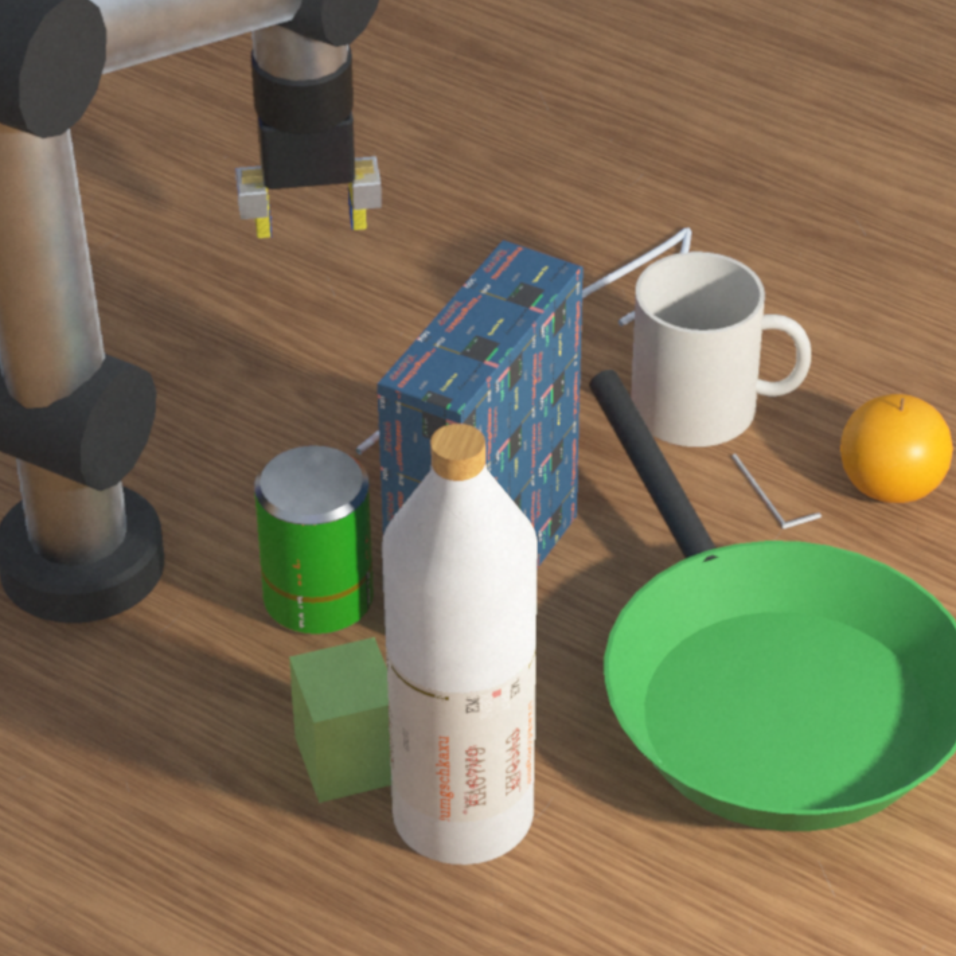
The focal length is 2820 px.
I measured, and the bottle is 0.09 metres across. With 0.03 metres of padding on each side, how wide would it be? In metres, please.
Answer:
0.15
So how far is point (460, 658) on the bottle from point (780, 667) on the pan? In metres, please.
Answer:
0.33
